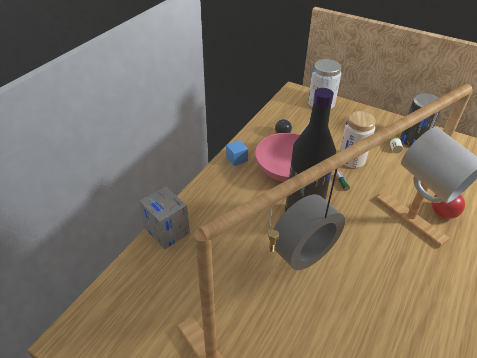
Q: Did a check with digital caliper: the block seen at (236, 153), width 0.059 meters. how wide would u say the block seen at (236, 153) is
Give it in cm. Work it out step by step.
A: Actual span = 5.9 cm (from the question)
Answer: 5.9 cm
